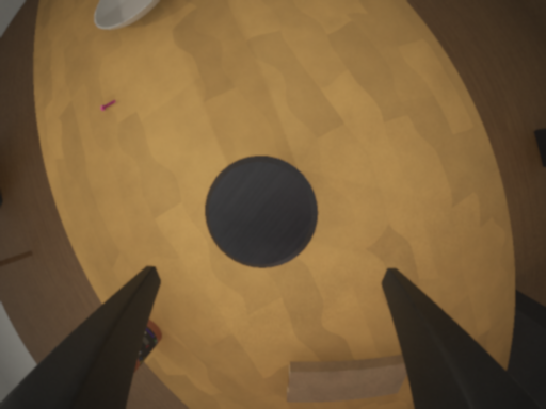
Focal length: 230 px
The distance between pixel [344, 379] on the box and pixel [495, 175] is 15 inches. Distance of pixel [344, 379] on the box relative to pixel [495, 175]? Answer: 15 inches
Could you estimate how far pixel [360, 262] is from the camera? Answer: 10.5 inches
